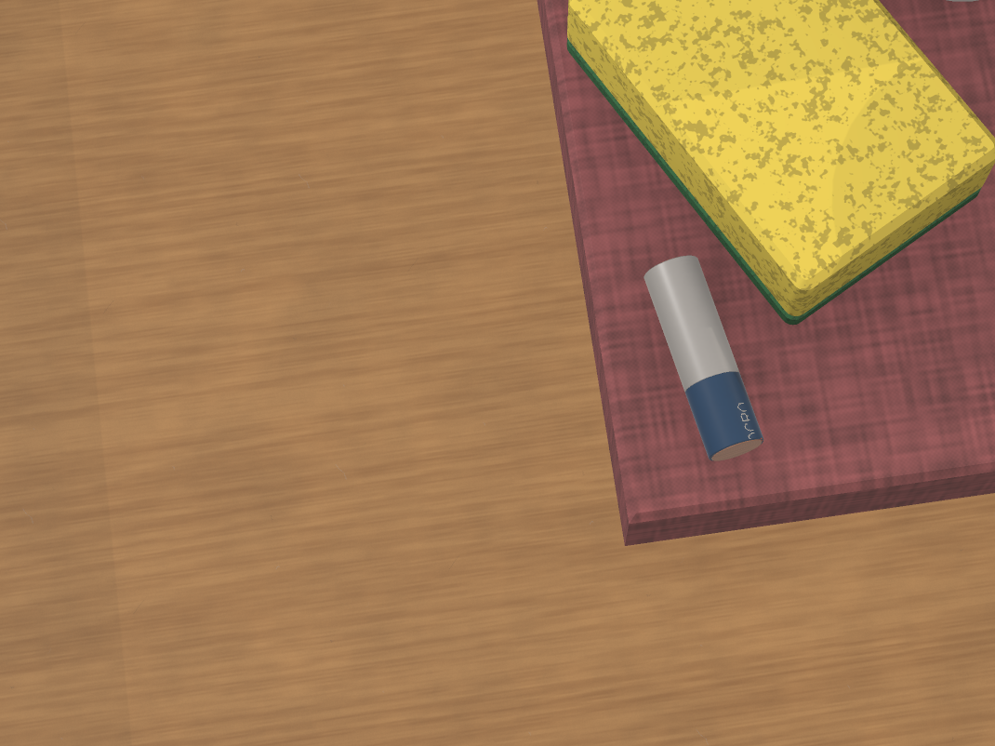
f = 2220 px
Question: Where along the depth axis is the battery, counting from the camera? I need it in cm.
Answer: 54.3 cm.

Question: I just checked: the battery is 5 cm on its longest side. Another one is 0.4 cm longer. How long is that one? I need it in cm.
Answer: 5.4 cm.

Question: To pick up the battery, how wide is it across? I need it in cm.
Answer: 1.4 cm.

